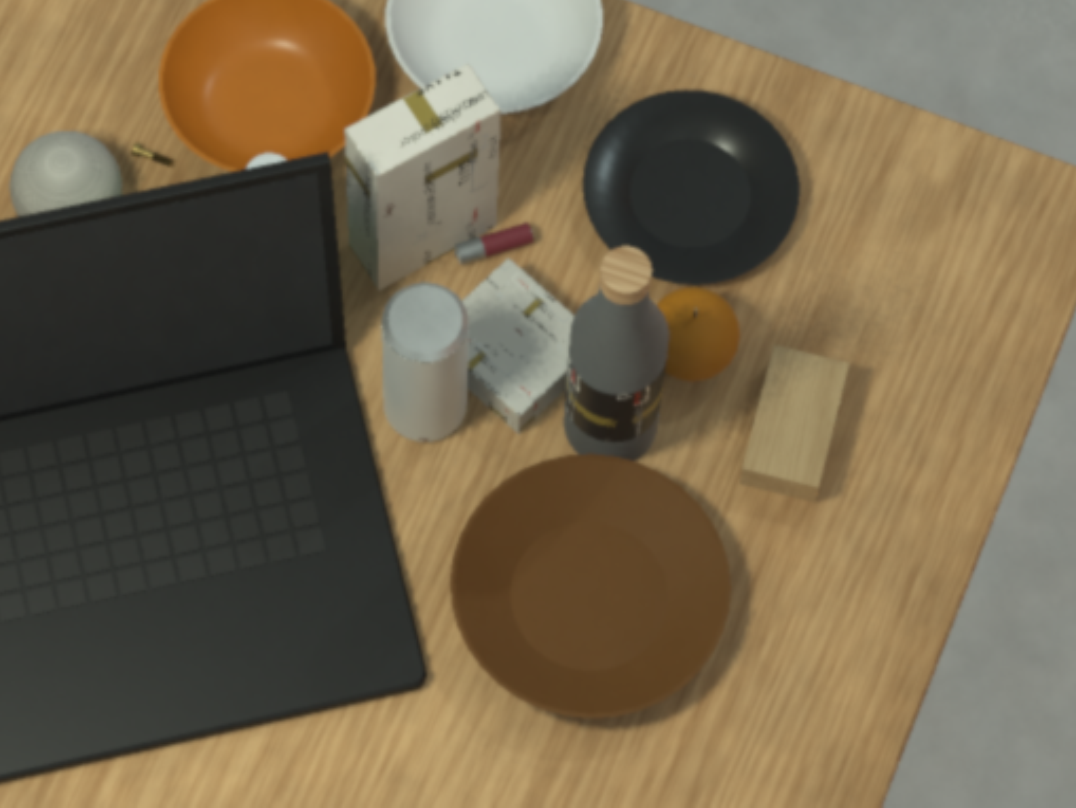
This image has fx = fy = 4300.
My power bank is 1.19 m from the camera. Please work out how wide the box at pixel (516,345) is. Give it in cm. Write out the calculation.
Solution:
Depth ≈ 272.3 cm
Edge pixels: (463, 300), (563, 390)
Span in the image = √((563 − 463)² + (390 − 300)²) = 135 px
Real span = depth × span in the image ÷ focal length = 272.3 × 135 ÷ 4300 = 8.5 cm
